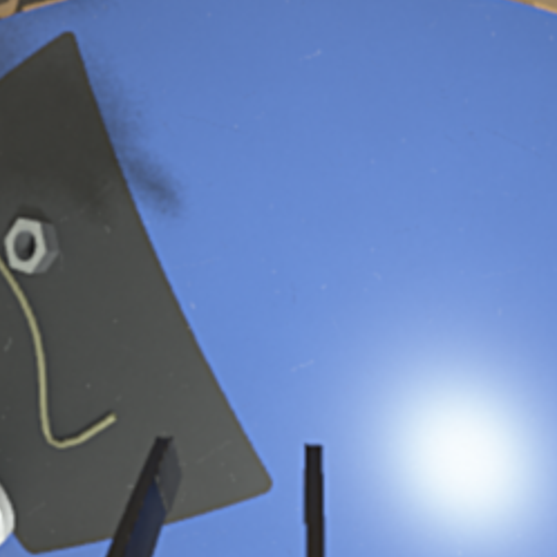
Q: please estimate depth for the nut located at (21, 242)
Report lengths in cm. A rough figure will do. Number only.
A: 24
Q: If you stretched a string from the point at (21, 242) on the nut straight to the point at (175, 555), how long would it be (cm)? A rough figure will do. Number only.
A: 25
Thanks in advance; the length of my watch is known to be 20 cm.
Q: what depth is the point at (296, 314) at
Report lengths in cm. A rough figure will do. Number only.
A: 24
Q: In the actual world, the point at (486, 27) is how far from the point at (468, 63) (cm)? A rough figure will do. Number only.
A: 4
